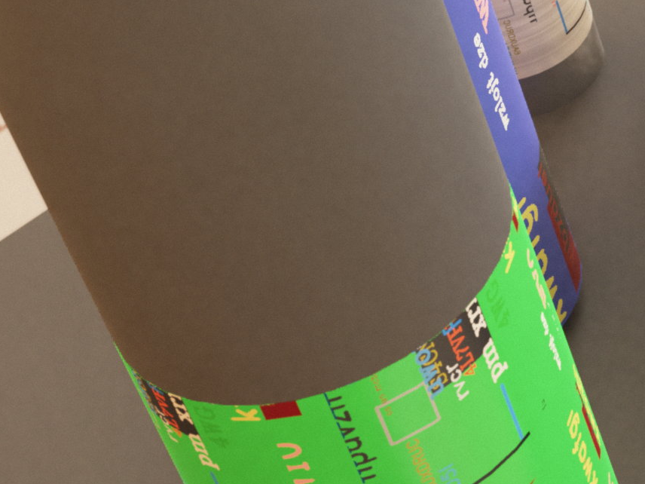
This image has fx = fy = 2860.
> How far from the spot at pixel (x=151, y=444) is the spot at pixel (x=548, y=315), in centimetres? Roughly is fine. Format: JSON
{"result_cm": 23}
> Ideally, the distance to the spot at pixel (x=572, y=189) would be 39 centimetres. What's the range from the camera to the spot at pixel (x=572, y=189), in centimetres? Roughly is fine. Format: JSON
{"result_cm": 83}
